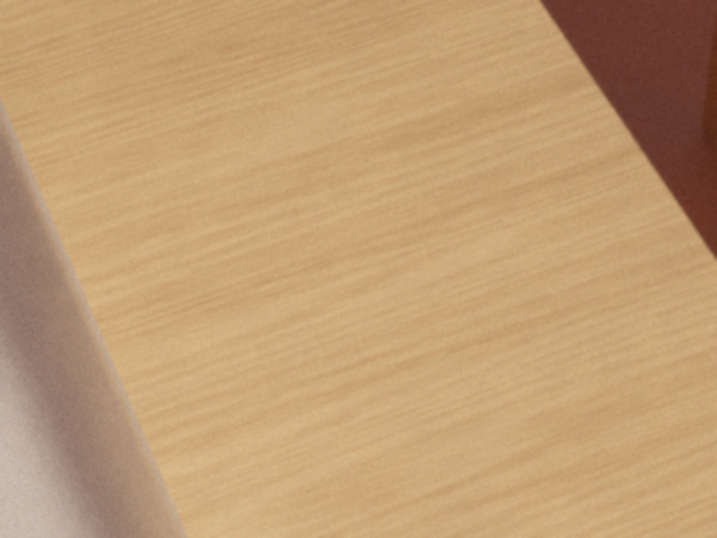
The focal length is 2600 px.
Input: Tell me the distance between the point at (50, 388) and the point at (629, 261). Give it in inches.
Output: 22.4in
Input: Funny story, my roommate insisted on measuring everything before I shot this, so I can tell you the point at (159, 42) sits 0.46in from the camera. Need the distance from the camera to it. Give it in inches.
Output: That 0.46in doesn't fit this picture. I'd estimate 49.8in.
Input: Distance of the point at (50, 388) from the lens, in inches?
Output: 25.2in
